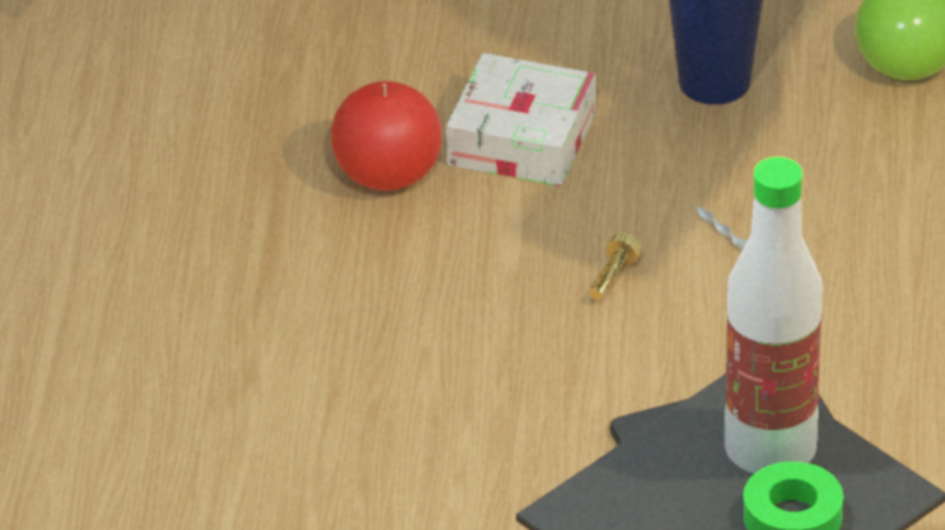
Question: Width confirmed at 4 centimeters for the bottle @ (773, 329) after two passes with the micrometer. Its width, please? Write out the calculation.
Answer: Actual span ≈ 4.0 cm (your figure)
Answer: 4.0 cm
